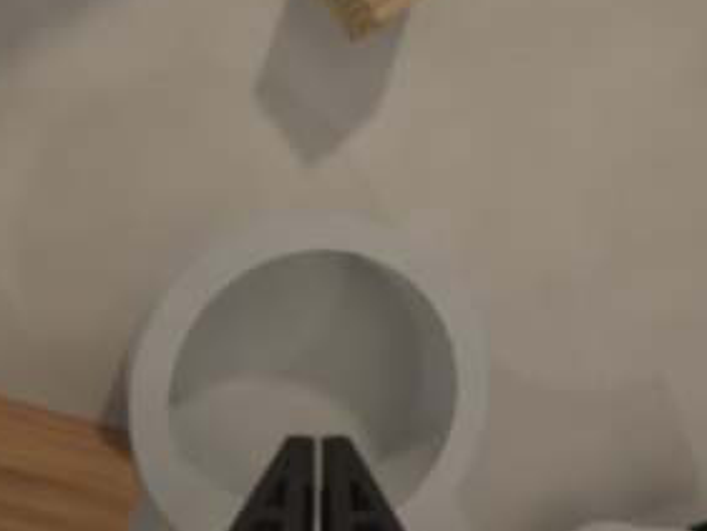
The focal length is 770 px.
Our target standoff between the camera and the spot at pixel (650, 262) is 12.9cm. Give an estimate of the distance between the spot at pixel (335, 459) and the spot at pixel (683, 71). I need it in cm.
My estimate is 17.2 cm.
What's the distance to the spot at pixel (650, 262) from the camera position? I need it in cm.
That's 25.1 cm.
